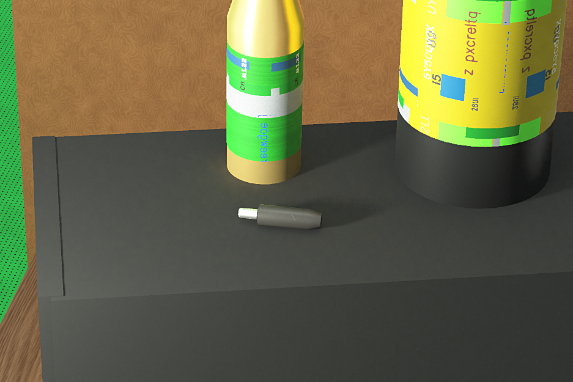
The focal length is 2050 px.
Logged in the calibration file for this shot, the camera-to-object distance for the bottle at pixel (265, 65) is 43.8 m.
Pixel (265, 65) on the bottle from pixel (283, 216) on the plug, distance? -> 3.2 inches
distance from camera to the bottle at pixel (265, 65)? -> Roughly 43.8 inches. The 43.8 m figure must have the wrong number or unit.
